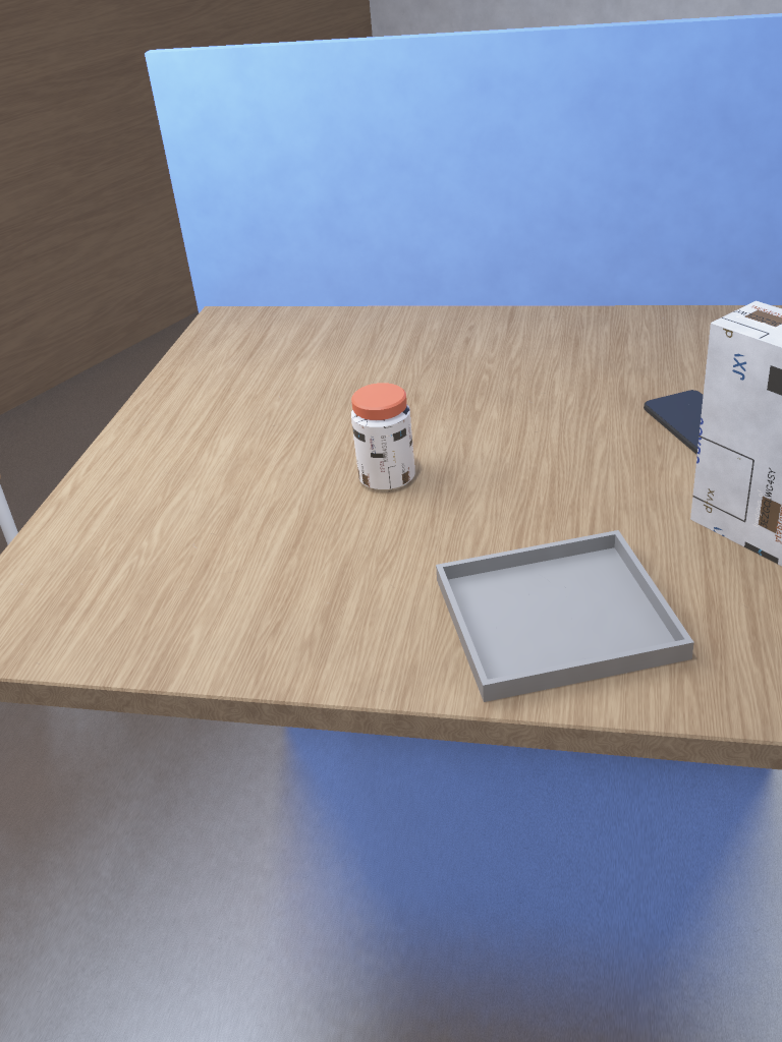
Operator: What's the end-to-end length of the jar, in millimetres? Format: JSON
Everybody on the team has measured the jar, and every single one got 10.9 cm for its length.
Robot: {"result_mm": 109}
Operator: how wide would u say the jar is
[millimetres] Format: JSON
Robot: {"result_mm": 59}
